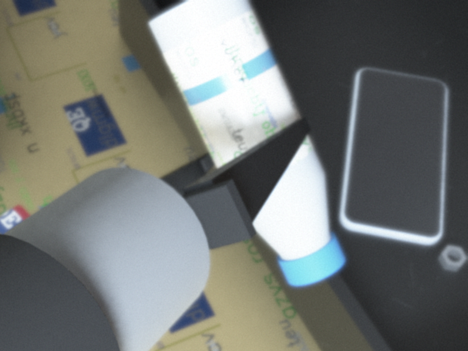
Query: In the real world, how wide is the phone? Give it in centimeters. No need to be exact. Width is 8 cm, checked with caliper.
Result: 8 cm
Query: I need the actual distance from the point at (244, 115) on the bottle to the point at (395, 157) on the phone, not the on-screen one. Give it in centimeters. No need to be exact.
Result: 33 cm
